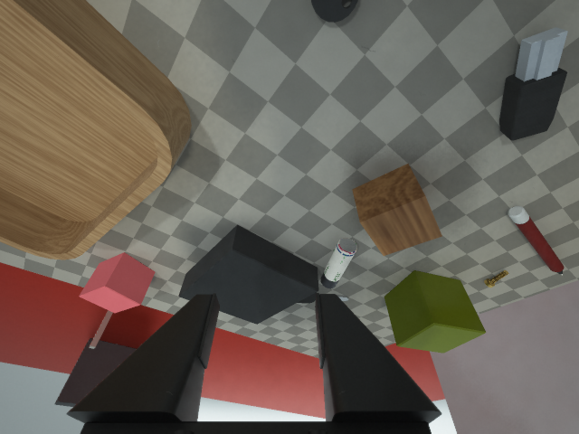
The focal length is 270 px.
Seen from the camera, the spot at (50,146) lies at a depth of 15 cm.
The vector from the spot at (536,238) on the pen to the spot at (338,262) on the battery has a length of 13 cm.
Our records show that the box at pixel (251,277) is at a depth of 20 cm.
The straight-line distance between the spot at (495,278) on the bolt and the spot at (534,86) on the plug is 18 cm.
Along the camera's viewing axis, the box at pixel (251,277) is 20 cm out.
